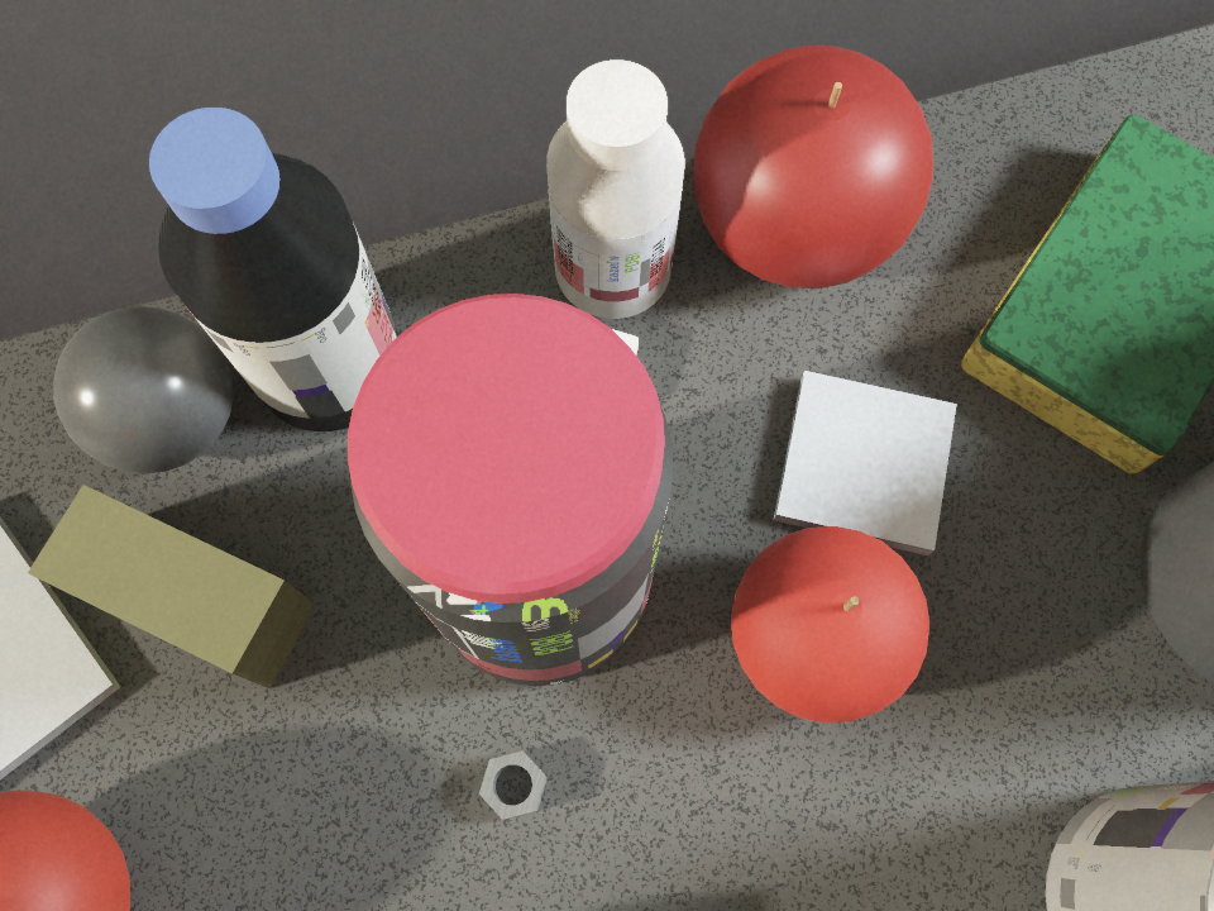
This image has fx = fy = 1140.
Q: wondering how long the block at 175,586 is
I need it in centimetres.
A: 8.3
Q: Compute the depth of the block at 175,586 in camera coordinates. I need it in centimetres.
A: 35.3
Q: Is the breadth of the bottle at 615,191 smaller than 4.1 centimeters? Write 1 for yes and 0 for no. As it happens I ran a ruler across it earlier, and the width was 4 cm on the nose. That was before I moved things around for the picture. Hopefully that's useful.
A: 1
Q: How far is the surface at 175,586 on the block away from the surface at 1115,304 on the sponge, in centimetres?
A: 31.2
